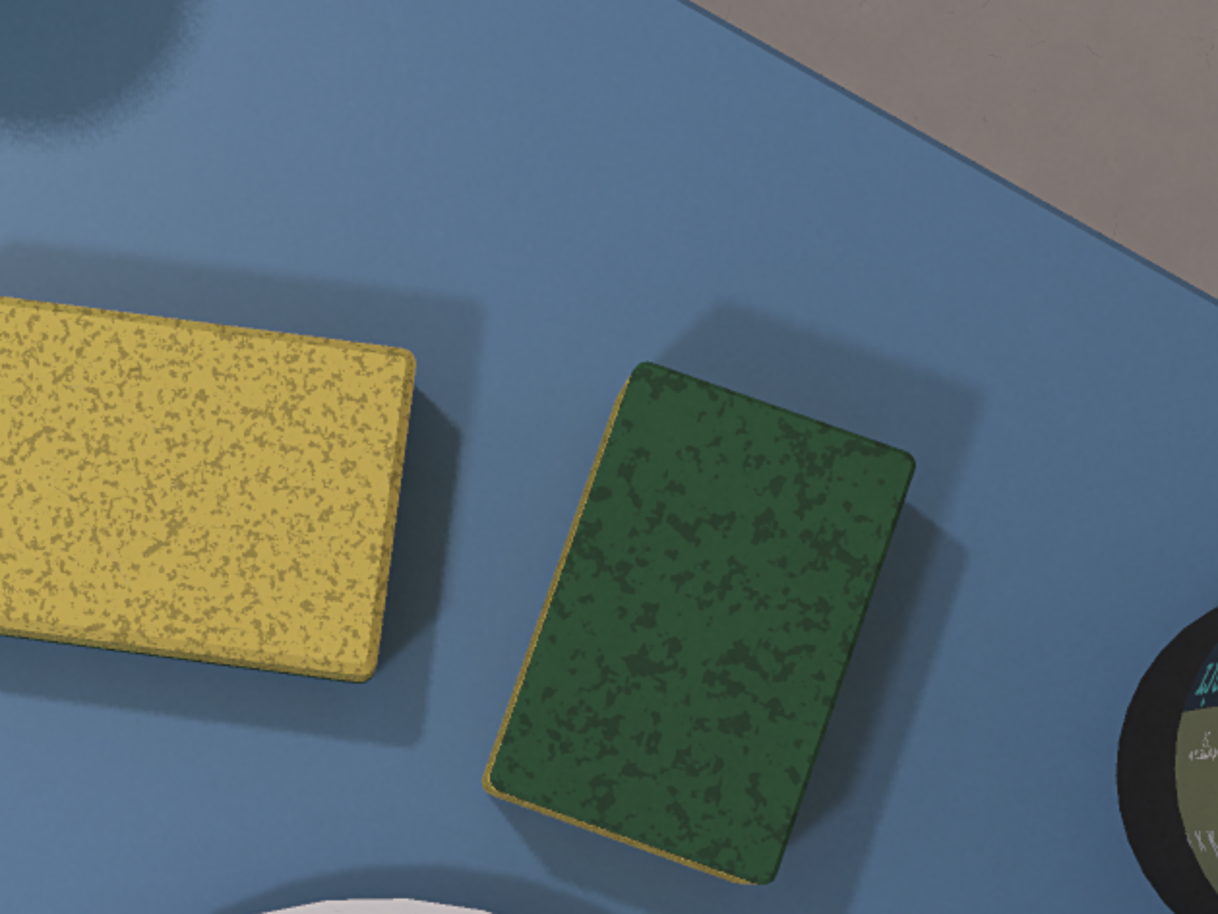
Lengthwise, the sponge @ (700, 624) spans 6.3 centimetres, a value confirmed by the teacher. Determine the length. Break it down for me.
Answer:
True size ≈ 6.3 cm (from the question)
So the length is 6.3 cm.
